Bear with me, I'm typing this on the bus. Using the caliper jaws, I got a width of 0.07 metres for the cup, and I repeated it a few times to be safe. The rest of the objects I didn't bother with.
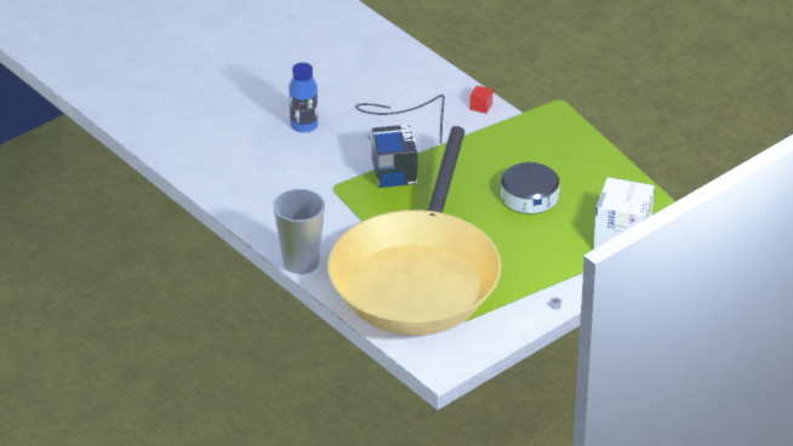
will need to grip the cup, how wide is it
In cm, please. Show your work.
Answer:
True size ≈ 7.0 cm (from the question)
So the width is 7.0 cm.
